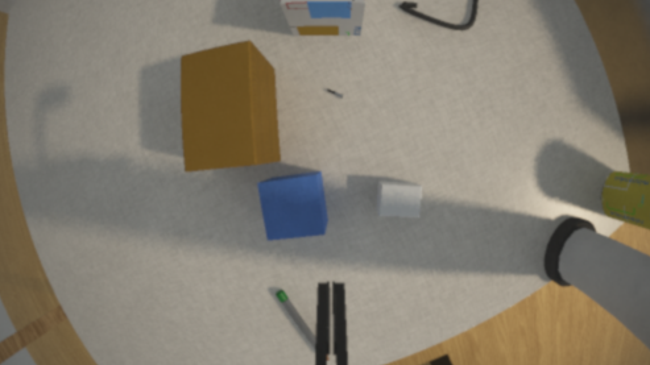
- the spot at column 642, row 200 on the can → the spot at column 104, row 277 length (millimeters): 702
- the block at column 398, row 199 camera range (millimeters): 247
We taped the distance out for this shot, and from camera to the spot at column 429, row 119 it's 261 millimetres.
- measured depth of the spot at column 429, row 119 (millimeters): 261
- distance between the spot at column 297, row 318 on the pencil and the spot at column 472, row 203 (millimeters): 222
